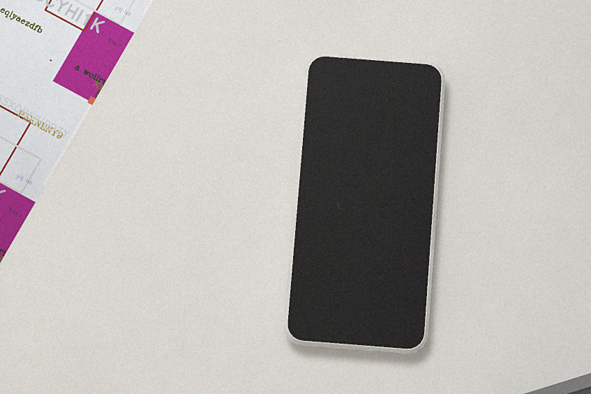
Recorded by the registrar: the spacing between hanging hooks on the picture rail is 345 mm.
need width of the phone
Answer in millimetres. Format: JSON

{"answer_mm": 70}

